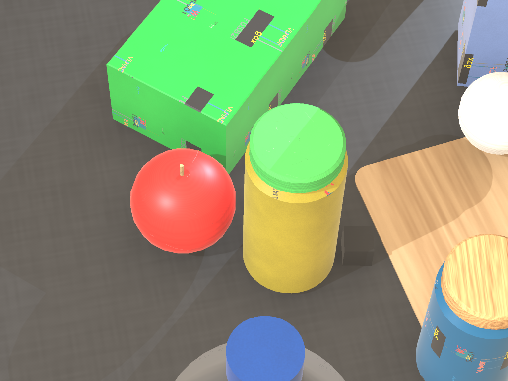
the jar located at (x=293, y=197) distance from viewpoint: 76 cm.
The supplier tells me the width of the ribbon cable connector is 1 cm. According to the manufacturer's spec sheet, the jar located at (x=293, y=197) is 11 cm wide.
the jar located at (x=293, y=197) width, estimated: 11 cm.
